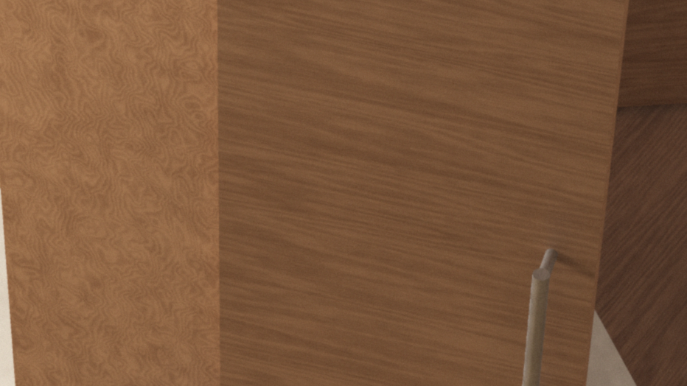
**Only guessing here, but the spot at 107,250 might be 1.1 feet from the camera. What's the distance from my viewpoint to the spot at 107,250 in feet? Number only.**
7.2

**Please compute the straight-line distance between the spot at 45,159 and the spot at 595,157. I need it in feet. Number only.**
1.3

